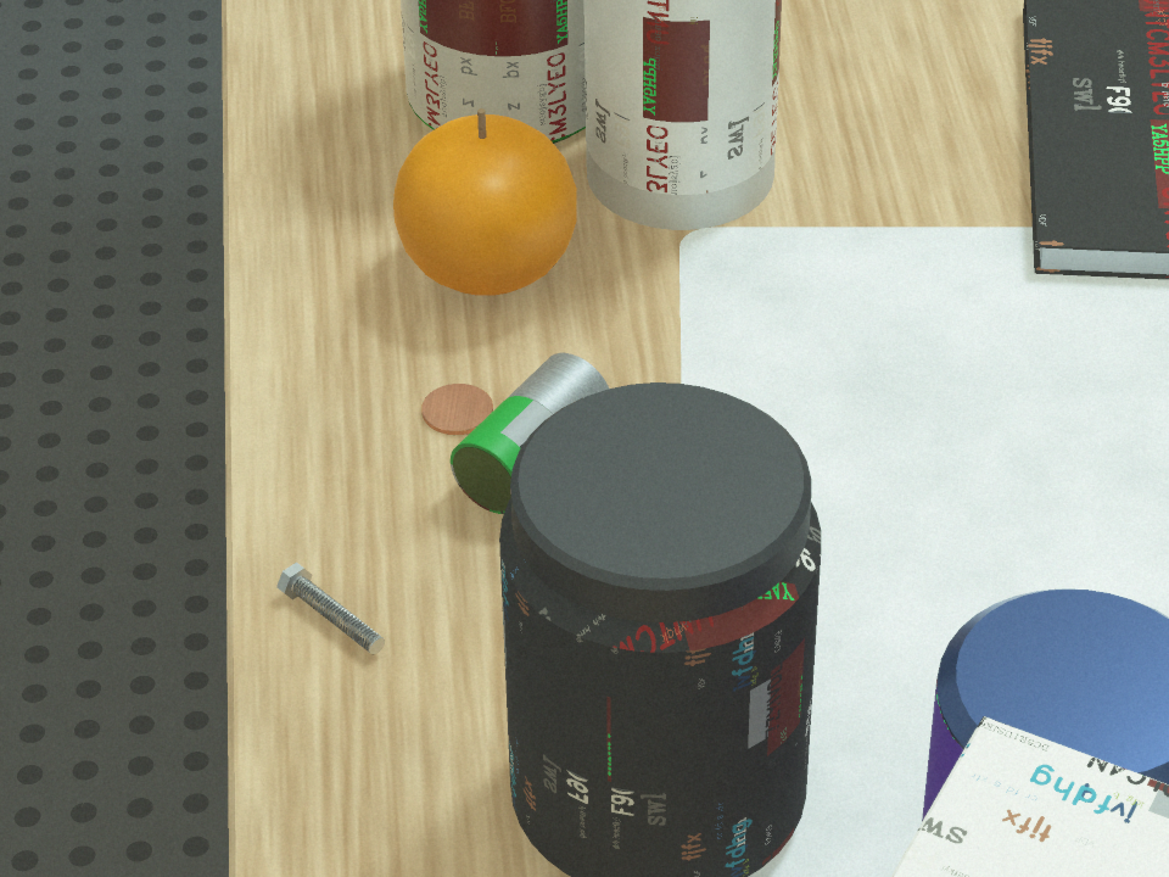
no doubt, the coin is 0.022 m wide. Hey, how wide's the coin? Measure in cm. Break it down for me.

Physical size = 2.2 cm (as stated)
There's nothing to calculate: the width is 2.2 cm.
